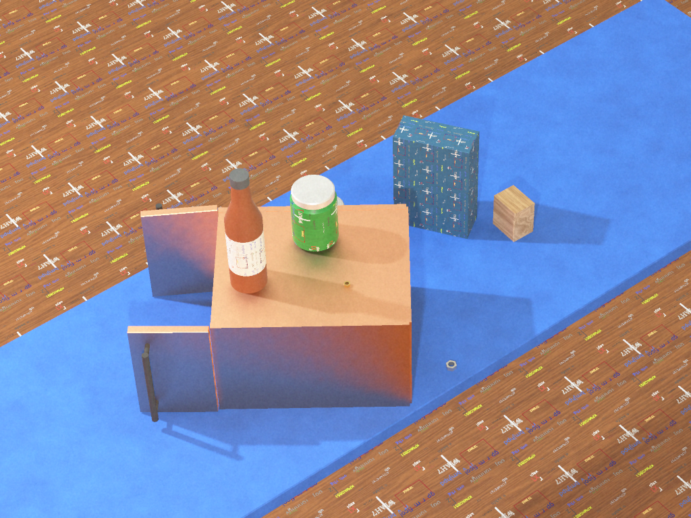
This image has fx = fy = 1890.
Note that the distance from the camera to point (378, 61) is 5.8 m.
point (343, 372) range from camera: 3.57 m
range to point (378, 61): 5.8 m
